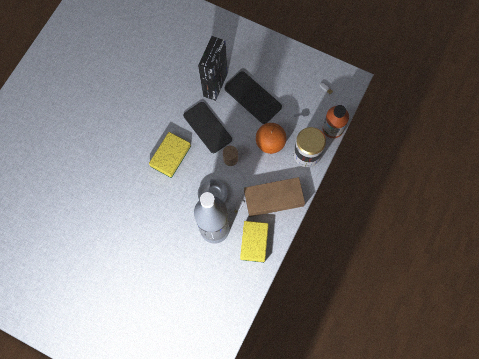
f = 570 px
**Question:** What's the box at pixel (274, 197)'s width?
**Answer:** It measures about 0.08 m.

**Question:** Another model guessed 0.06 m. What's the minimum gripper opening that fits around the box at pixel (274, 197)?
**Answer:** 0.08 m wide.

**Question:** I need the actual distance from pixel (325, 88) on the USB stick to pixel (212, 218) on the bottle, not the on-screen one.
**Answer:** I get 0.55 m.

